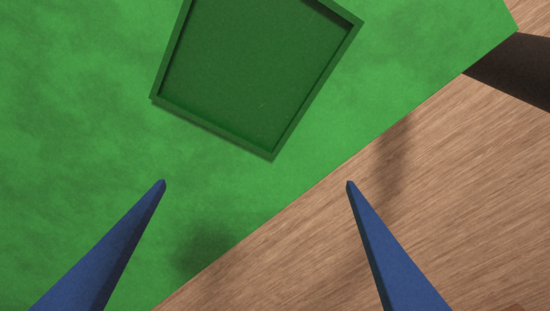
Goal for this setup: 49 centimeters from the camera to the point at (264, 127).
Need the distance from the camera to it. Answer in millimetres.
355mm.
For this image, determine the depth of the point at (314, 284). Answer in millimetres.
1497mm.
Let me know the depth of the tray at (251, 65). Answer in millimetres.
319mm.
